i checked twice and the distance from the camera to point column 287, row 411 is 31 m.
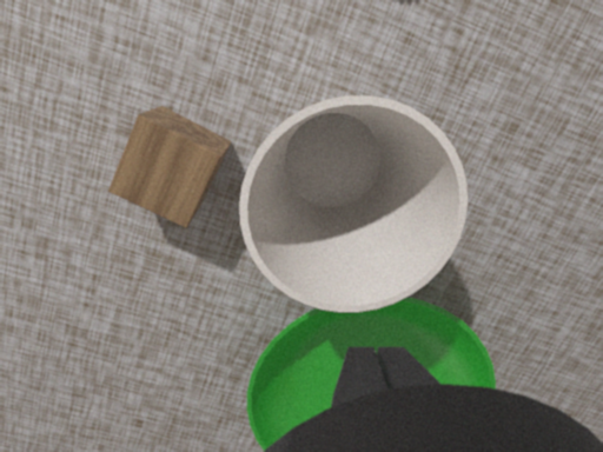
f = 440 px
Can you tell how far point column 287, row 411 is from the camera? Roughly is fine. 31 m can't be right. It looks like about 31 centimetres.
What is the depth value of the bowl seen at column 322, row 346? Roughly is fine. 30 centimetres
